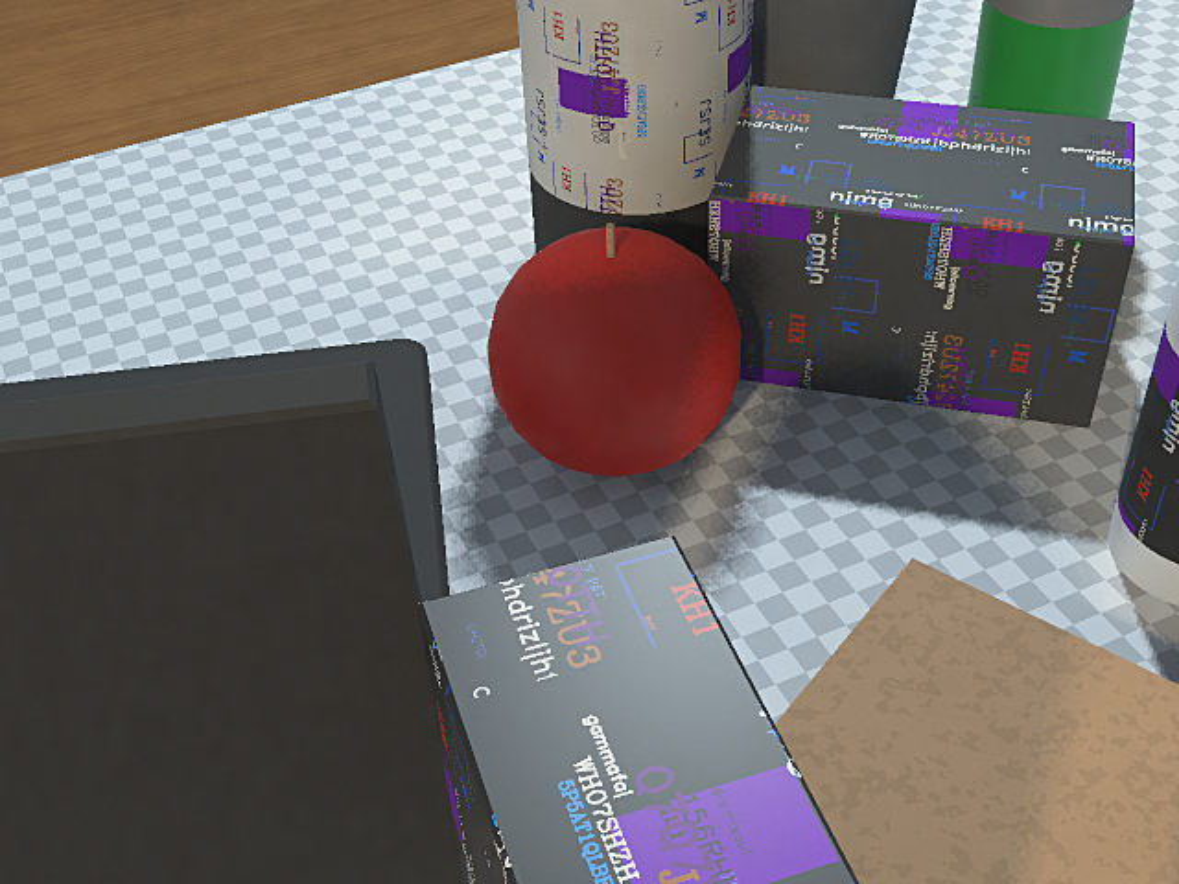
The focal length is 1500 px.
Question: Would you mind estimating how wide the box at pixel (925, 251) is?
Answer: 0.121 m

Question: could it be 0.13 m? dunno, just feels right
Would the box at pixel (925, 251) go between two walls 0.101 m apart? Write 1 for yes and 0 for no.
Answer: 0

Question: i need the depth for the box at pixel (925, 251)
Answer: 0.44 m

